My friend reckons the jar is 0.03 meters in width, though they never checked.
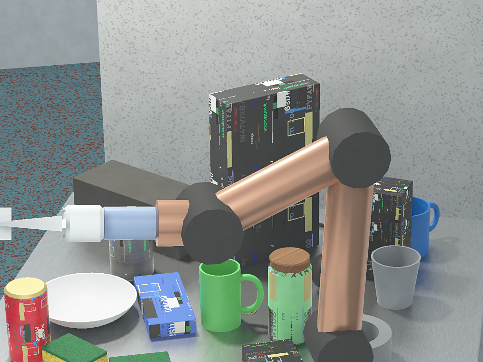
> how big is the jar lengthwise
0.14 meters
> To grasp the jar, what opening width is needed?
0.07 meters
